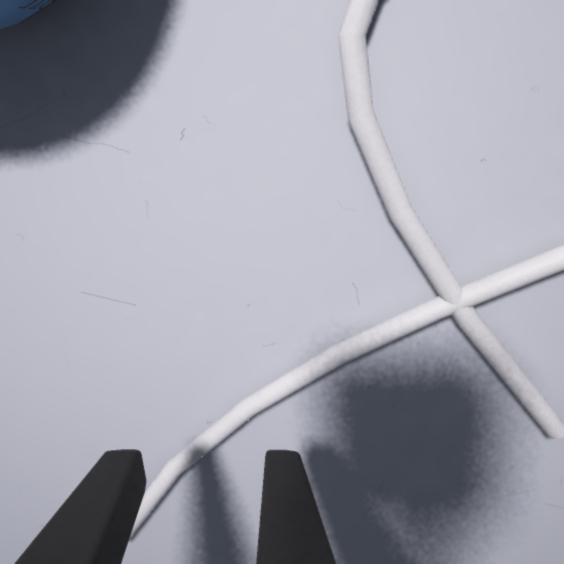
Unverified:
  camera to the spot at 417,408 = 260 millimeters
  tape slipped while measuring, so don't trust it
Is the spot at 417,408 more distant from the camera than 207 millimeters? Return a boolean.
false
